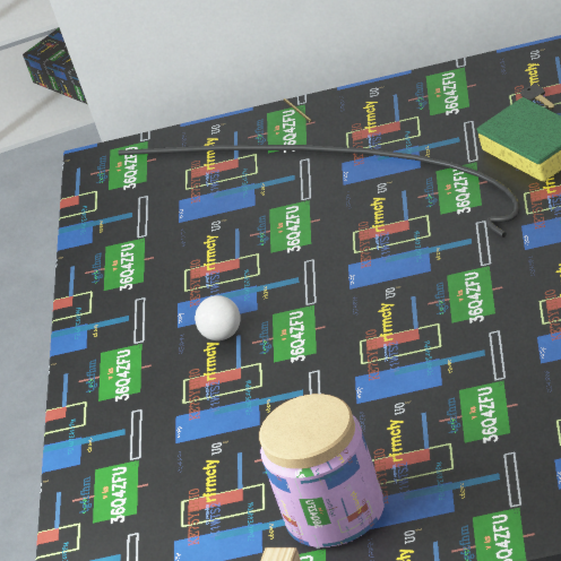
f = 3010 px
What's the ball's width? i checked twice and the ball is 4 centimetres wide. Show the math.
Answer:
True size ≈ 4.0 cm, as given
Answer: 4.0 cm
